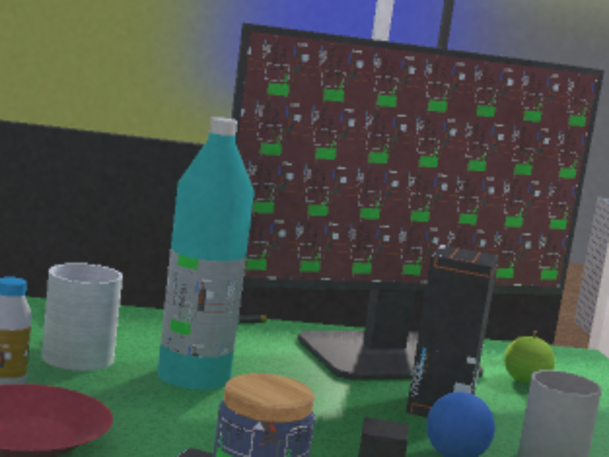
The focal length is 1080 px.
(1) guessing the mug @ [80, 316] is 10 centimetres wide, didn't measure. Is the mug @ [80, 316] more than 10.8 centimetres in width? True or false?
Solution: false
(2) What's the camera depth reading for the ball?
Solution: approximately 111.5 centimetres
